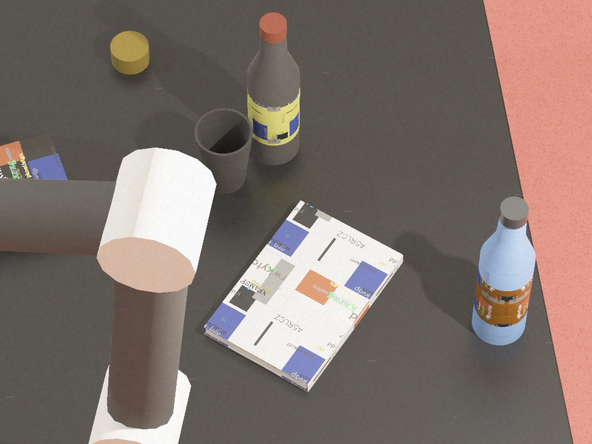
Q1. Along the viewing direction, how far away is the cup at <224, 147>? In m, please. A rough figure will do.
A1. 2.9

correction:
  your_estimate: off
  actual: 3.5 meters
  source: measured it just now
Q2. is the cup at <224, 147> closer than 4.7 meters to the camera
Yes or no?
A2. Yes.

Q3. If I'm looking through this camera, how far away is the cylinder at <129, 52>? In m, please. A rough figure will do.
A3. 3.6

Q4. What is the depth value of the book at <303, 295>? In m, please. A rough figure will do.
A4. 3.4

